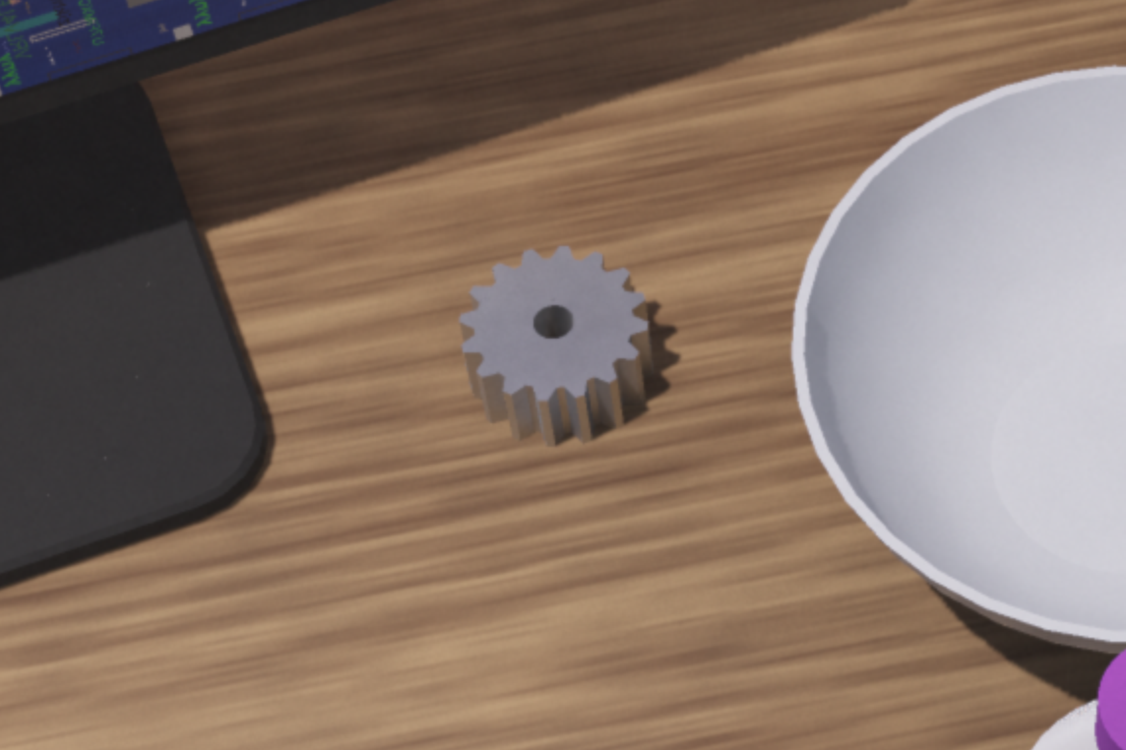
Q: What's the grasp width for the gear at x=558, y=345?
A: 5.1 cm
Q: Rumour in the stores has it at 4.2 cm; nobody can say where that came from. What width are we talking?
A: 5.1 cm
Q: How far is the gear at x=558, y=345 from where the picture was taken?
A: 82.6 cm
